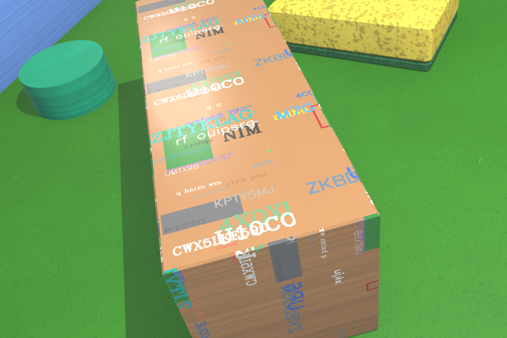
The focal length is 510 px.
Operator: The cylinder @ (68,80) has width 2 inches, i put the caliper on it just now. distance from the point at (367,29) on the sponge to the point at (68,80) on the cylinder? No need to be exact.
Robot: 7 inches
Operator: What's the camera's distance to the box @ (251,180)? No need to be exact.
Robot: 6 inches
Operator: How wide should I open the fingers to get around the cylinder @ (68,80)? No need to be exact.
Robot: 2 inches
